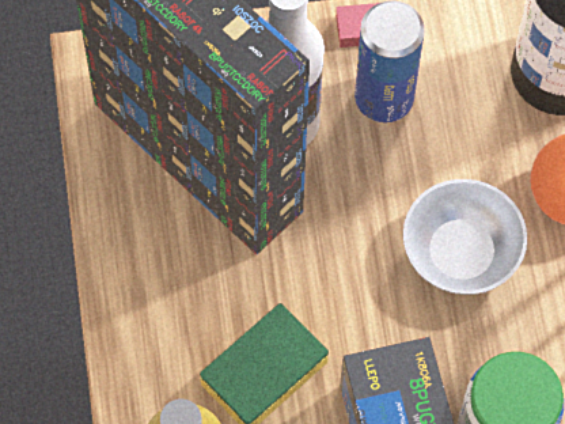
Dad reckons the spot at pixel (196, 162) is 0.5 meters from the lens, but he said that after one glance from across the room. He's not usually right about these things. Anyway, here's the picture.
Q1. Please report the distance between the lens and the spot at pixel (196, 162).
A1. Approximately 1.7 meters.

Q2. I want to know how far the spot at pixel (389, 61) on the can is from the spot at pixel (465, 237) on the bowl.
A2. It's about 0.2 meters.

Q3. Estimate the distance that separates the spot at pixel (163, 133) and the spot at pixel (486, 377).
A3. 0.3 meters or so.

